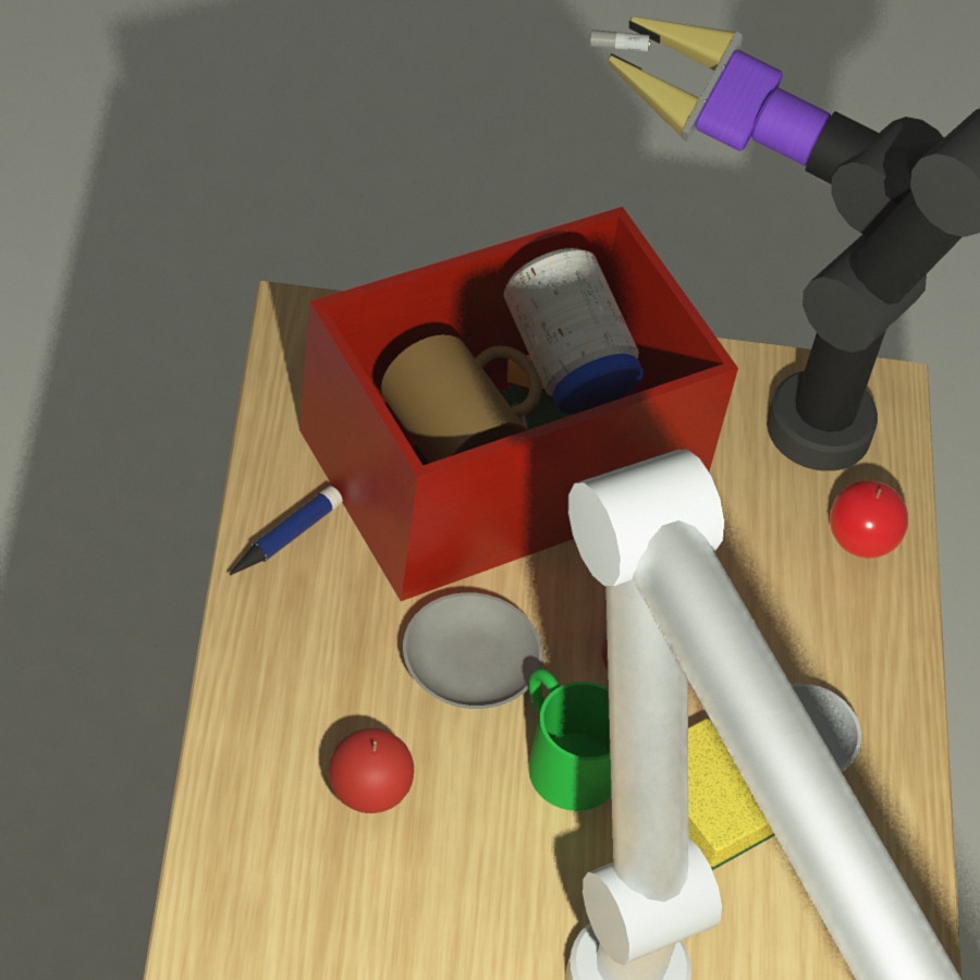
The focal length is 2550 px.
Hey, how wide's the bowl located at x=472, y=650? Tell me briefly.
Approximately 0.11 metres.
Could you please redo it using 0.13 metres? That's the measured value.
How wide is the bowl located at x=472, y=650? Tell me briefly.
Using the given value, 0.13 metres.
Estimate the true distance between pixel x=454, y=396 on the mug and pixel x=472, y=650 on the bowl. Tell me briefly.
0.24 metres
